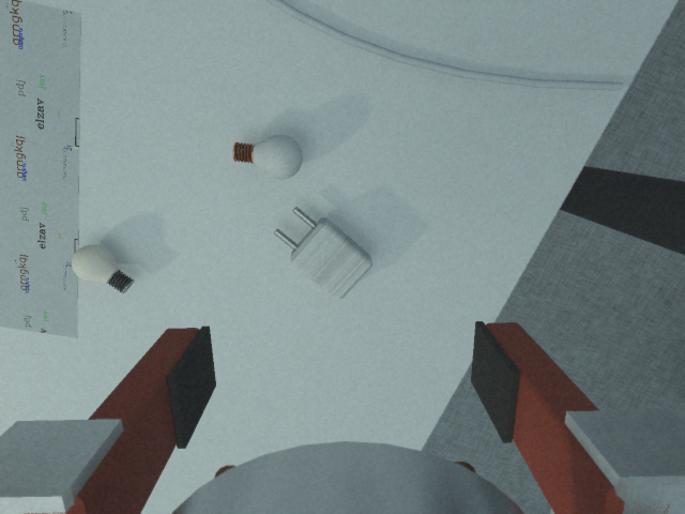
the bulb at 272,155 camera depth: 24.3 centimetres.
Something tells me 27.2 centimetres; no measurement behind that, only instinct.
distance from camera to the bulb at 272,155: 24.3 centimetres.
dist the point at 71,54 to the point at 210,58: 8.1 centimetres.
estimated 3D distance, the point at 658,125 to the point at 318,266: 134.5 centimetres.
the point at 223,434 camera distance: 33 centimetres.
